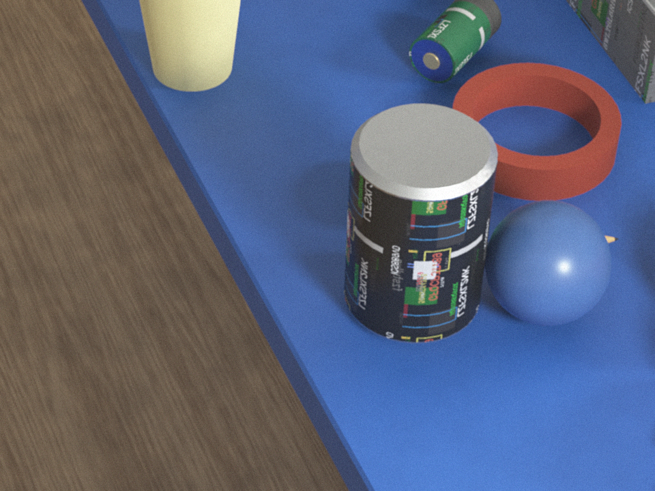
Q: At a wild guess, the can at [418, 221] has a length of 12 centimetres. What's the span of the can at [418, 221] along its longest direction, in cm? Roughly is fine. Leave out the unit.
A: 13
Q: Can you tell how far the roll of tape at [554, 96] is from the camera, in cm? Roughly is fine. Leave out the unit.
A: 105
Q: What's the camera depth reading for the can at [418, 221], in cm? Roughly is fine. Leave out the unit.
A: 85
